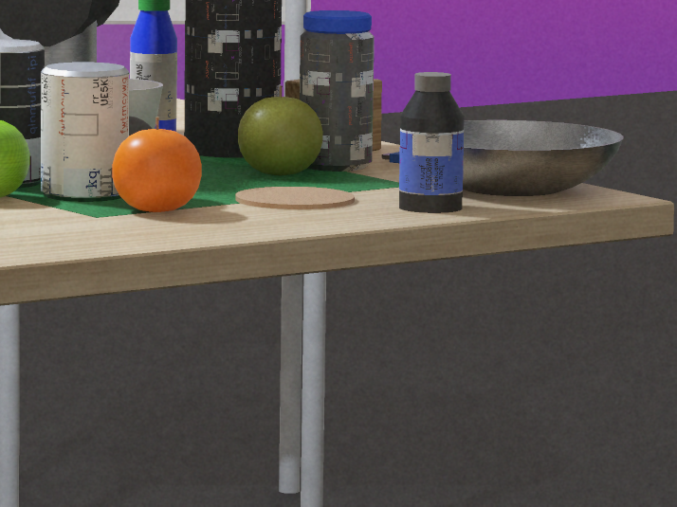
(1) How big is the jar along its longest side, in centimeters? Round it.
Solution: 14 cm
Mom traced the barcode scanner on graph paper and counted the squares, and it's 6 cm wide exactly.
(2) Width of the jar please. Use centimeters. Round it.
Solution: 6 cm
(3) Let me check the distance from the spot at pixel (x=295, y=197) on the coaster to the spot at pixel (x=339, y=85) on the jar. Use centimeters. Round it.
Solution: 19 cm
